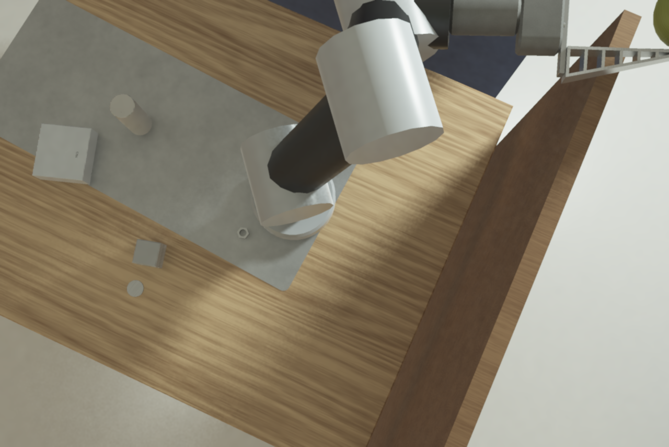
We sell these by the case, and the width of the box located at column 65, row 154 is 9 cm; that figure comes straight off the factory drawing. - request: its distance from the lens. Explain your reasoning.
True size = 9.0 cm (from the question)
Endpoints: (37, 149), (93, 158)
Size in the image = sqrt((93 - 37)**2 + (158 - 149)**2) = 57 px
Focal length ~ 630 px
Distance = focal length * true size / size in the image = 630 * 9.0 / 57 = 99.5 cm
